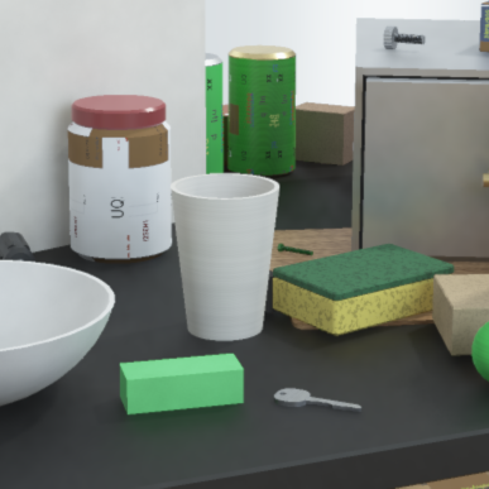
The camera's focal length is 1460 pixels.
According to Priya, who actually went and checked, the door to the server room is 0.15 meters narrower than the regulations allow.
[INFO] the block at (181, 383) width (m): 0.029
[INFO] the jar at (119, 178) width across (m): 0.076
